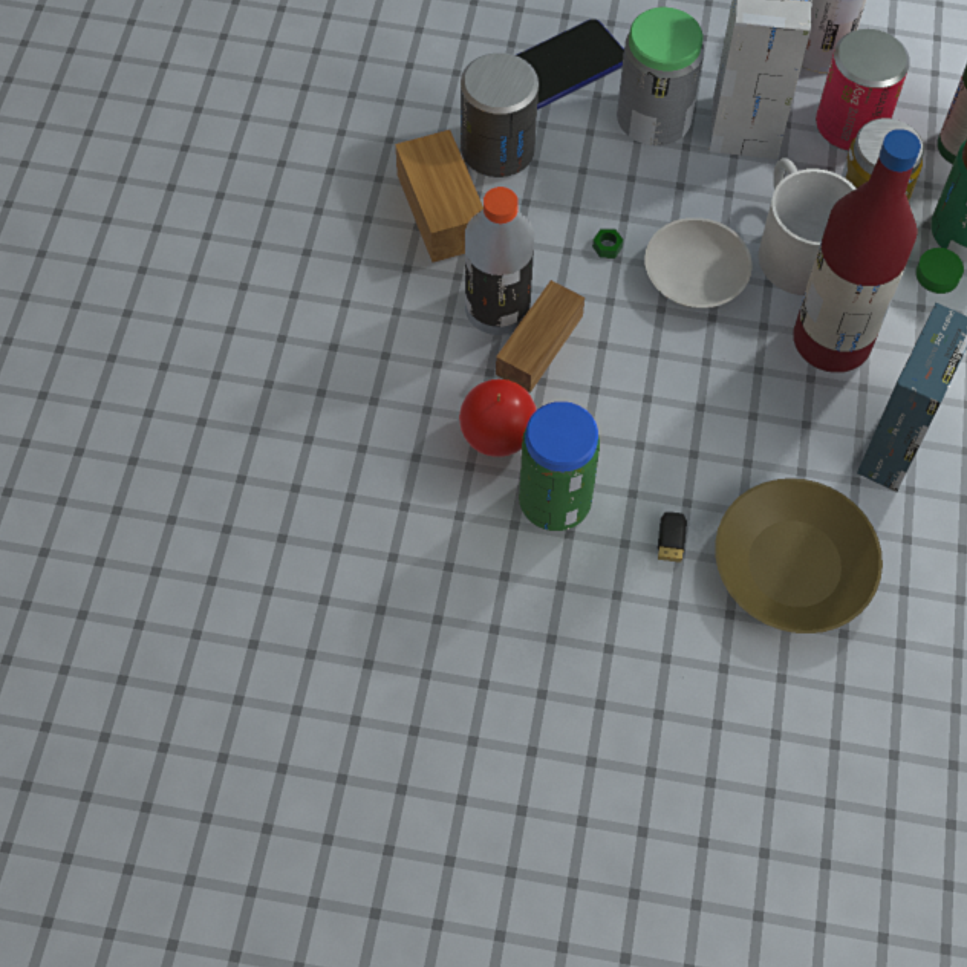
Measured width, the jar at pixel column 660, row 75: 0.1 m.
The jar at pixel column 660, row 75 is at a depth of 2.16 m.
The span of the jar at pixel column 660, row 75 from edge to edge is 0.1 m.
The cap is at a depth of 2.18 m.
